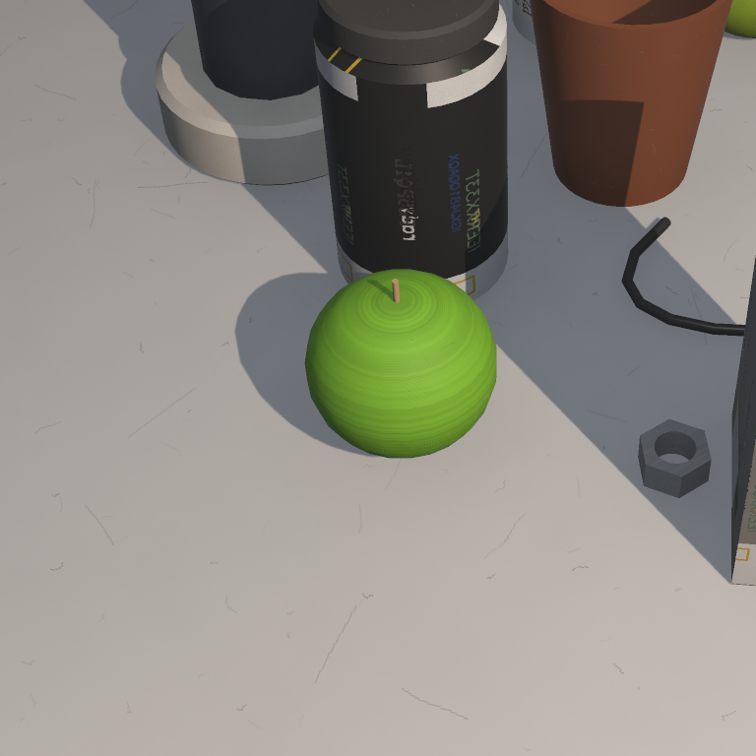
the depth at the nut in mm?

It's about 637 mm away.

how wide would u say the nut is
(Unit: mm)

It measures about 28 mm.

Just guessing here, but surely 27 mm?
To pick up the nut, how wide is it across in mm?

About 28 mm.

